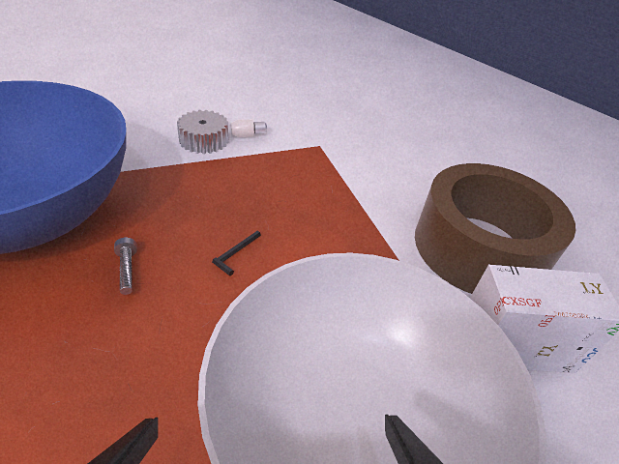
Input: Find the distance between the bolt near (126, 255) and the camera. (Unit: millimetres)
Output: 305 millimetres
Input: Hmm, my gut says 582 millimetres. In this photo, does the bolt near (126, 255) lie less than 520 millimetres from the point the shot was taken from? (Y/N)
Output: Y
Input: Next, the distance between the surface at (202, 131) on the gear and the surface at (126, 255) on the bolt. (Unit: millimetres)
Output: 157 millimetres
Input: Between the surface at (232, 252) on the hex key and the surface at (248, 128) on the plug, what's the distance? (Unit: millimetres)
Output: 165 millimetres
